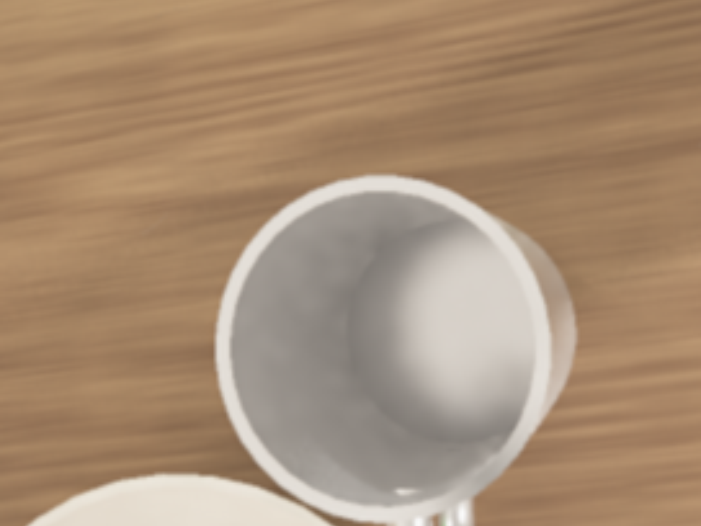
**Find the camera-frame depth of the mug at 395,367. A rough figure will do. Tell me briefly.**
Looks like 0.36 m.

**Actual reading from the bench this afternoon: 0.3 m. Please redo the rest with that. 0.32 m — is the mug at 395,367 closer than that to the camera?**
Yes

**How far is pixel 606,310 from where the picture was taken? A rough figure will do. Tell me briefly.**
It's 0.29 m away.

